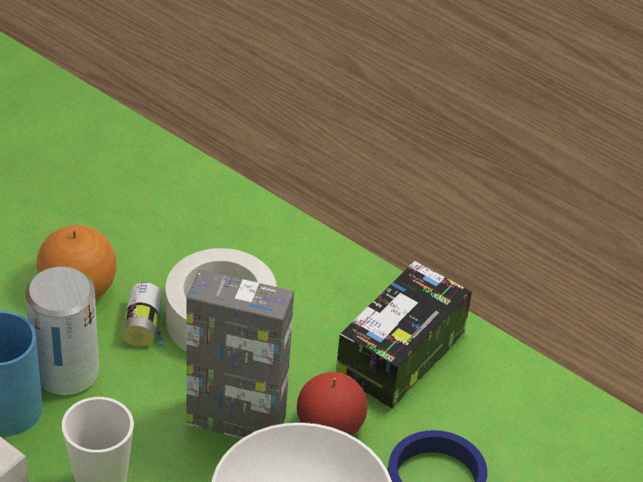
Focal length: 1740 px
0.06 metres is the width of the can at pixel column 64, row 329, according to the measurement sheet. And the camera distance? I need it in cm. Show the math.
Actual span ≈ 6.0 cm (your figure)
Edges: (36, 332), (96, 329)
Span in pixels = √((96 − 36)² + (332 − 329)²) = 60 px
Distance = focal length × actual span ÷ span in pixels = 1740 × 6.0 ÷ 60 = 174.0 cm
